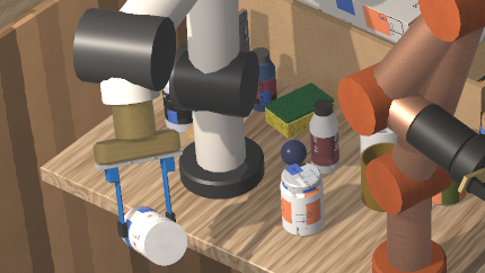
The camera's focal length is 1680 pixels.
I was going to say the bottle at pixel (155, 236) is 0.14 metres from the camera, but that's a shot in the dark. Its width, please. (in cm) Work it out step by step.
Distance from the camera: about 229.9 cm
Opposite edges: (141, 252), (165, 217)
Span in the image = sqrt((165 - 141)^2 + (252 - 217)^2) = 42 px
True span = distance from the camera * span in the image / focal length = 229.9 * 42 / 1680 = 5.7 cm
